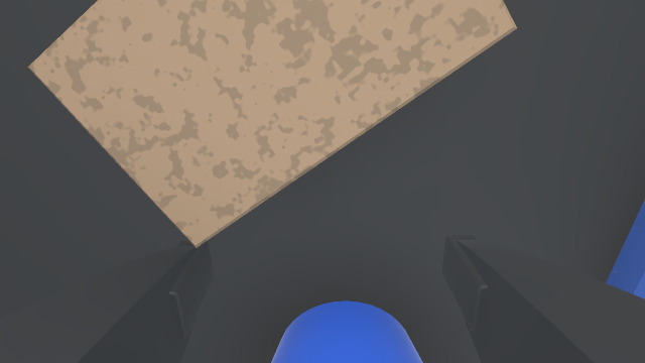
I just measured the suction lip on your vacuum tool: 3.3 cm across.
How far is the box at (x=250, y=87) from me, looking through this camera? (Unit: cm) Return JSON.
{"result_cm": 7.1}
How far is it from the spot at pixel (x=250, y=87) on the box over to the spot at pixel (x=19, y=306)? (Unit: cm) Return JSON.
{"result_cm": 17.4}
